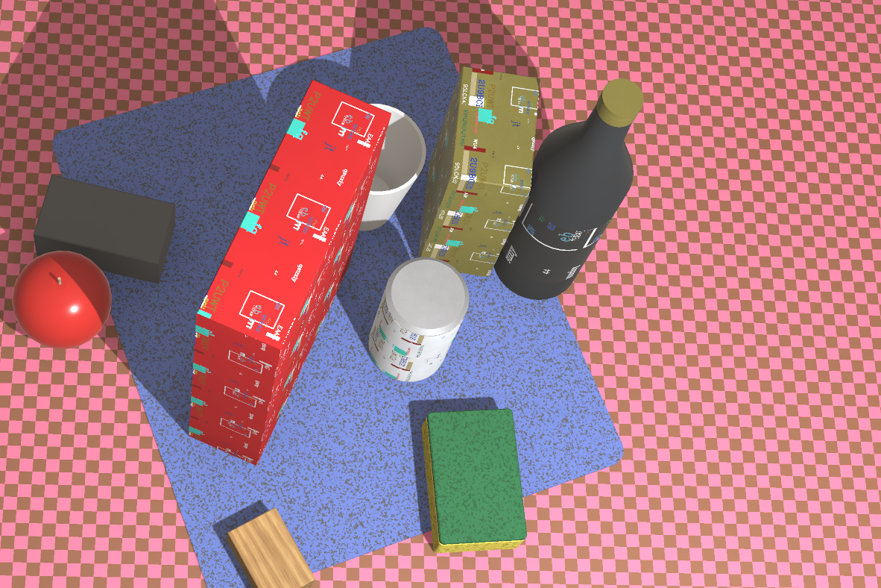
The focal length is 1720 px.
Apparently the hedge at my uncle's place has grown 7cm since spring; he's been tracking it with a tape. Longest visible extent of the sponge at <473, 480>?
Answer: 11cm
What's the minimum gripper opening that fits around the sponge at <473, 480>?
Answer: 7cm
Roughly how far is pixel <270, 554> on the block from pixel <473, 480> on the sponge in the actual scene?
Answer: 17cm
